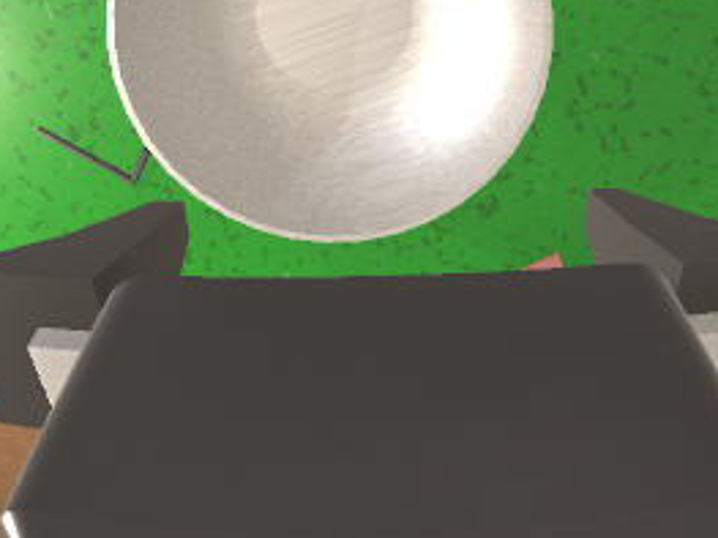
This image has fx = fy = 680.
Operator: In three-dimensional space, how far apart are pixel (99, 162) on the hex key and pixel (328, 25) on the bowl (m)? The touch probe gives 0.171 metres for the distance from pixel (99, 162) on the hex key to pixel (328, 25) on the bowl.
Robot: 0.171 metres
